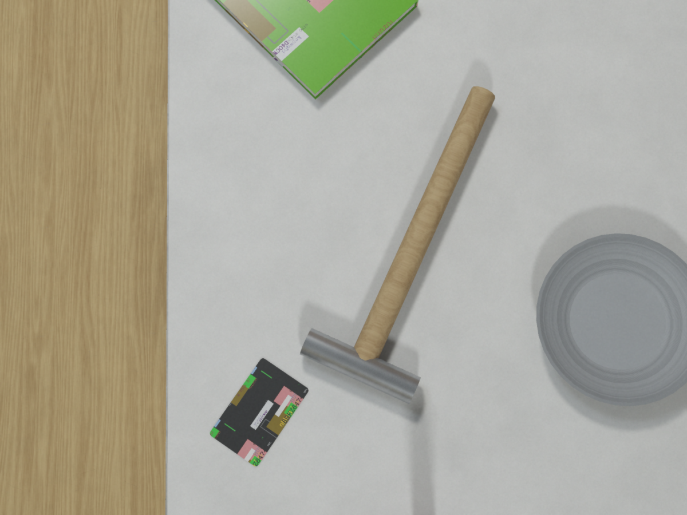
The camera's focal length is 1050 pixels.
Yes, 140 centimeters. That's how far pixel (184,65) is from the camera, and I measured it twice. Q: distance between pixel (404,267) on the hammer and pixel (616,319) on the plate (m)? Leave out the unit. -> 0.278
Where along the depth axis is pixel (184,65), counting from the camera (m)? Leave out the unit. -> 1.4
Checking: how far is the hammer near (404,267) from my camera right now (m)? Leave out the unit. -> 1.31
